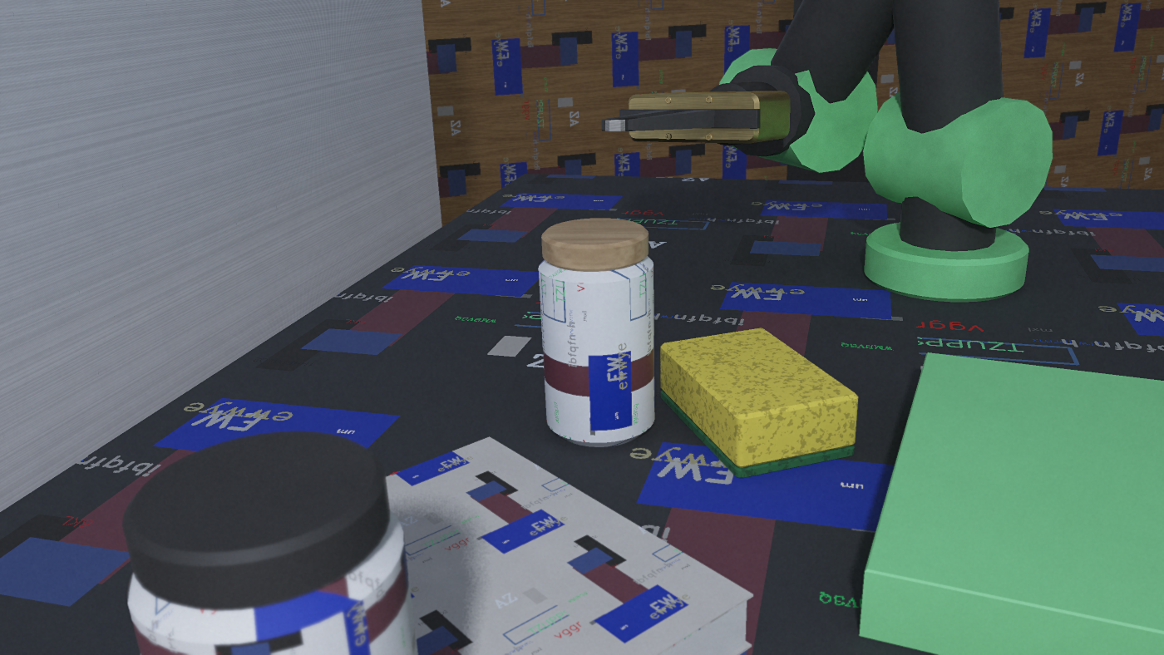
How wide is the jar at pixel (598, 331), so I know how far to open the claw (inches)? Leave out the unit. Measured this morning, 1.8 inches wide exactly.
1.8
